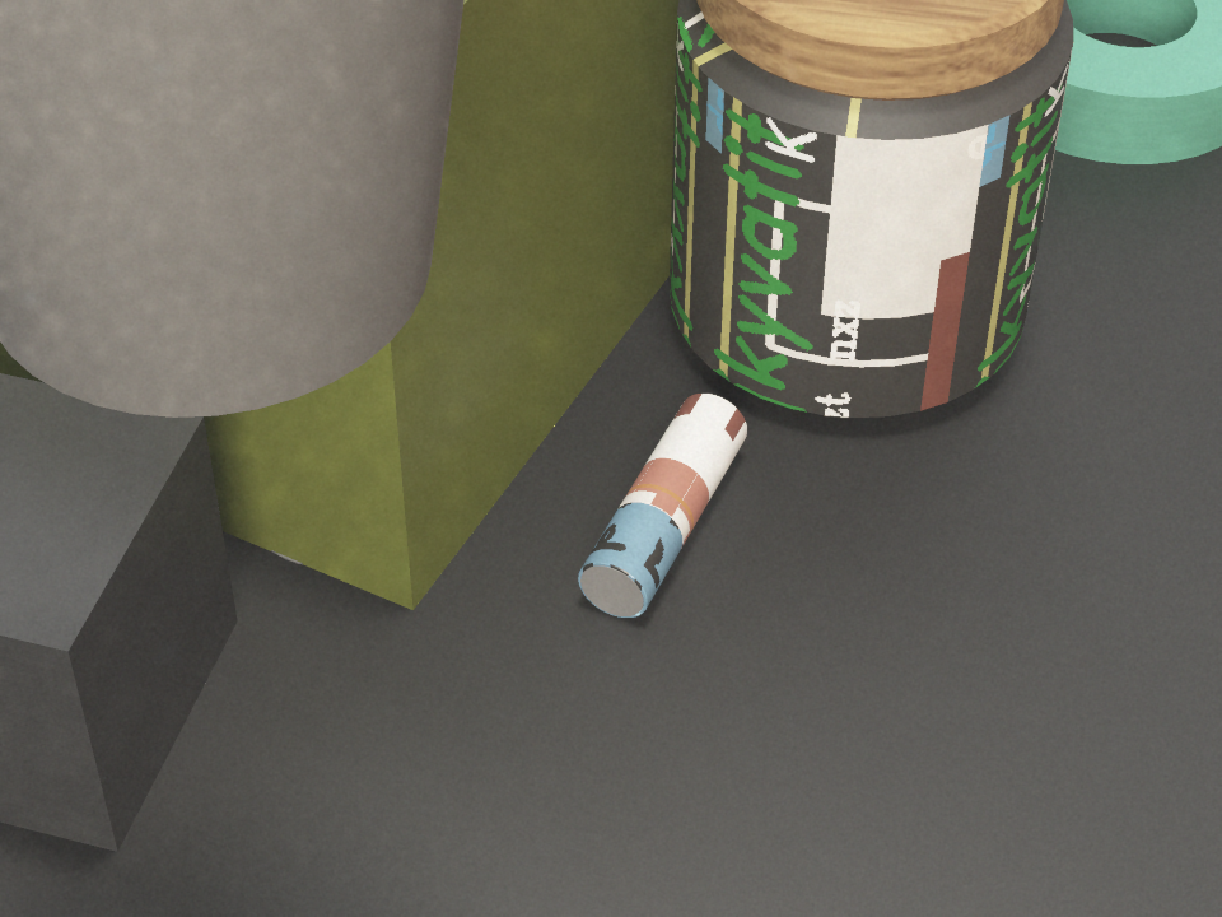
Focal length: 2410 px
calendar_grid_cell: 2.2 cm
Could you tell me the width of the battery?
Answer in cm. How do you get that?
Distance ≈ 45.9 cm
Edge pixels: (633, 486), (694, 523)
Apparent size = √((694 - 633)² + (523 - 486)²) = 71 px
True size = distance · apparent size / focal length = 45.9 · 71 / 2410 = 1.4 cm
